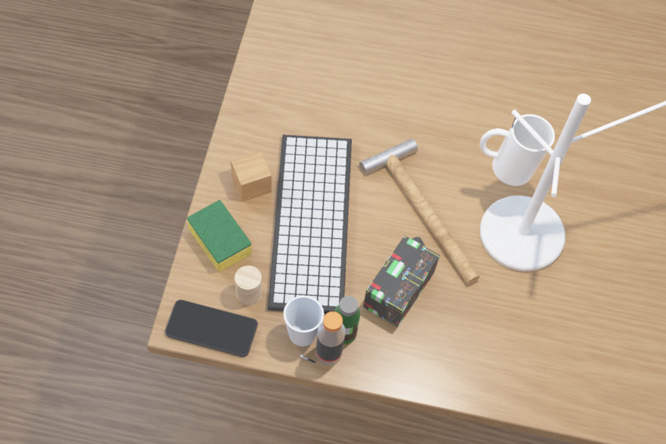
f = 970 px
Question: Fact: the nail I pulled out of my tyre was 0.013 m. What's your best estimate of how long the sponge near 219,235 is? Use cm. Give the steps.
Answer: Distance ≈ 169.7 cm
Endpoints: (201, 209), (237, 261)
Size in pixels = √((237 − 201)² + (261 − 209)²) = 63 px
True size = distance × size in pixels ÷ focal length = 169.7 × 63 ÷ 970 = 11.0 cm
